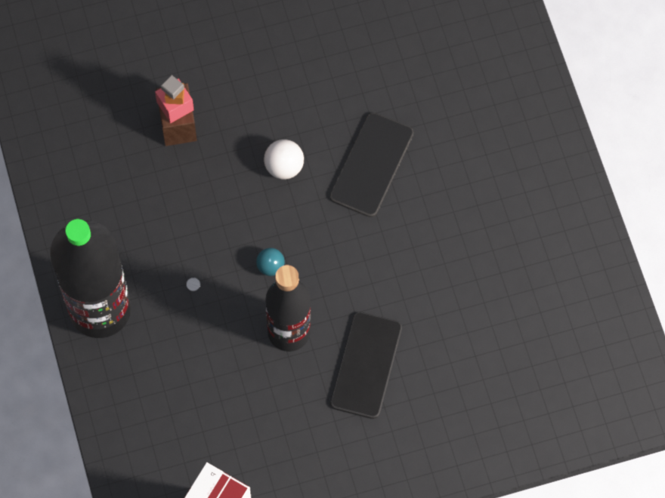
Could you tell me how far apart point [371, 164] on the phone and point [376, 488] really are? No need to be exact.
I'd say 0.5m.

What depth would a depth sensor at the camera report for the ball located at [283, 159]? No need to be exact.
It's roughly 3.1m from the lens.

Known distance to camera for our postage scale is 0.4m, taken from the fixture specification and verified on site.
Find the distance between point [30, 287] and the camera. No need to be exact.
About 3.7m from the camera.

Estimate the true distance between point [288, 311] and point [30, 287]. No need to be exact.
Estimated: 0.9m.

